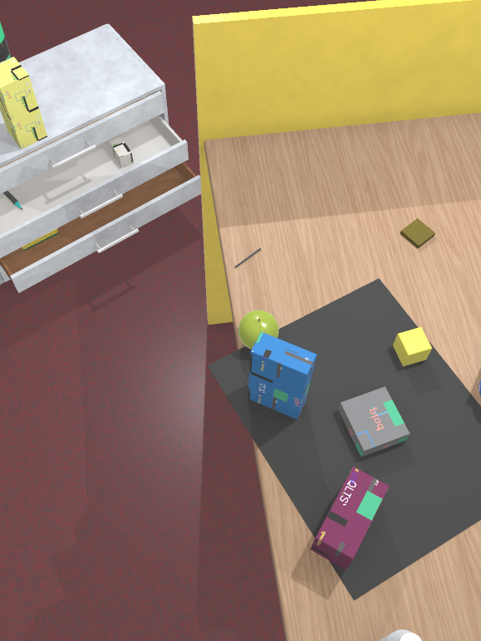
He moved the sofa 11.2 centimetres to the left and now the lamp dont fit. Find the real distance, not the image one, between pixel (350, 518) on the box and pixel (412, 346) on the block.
32.7 centimetres
